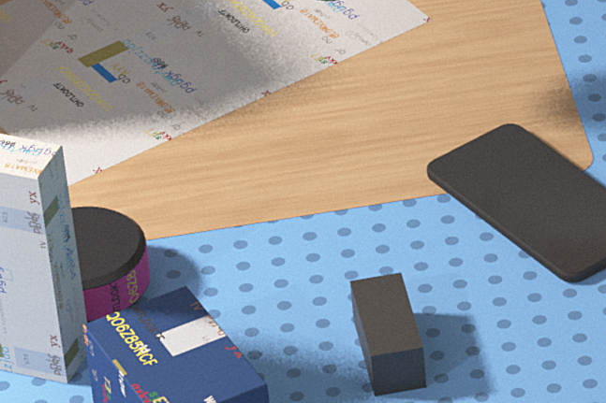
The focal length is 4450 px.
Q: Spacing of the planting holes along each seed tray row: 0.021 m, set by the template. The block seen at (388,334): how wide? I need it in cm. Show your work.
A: Distance ~ 277.3 cm
Endpoints: (360, 341), (417, 326)
Size in pixels = sqrt((417 - 360)**2 + (341 - 326)**2) = 59 px
Physical size = distance * size in pixels / focal length = 277.3 * 59 / 4450 = 3.7 cm
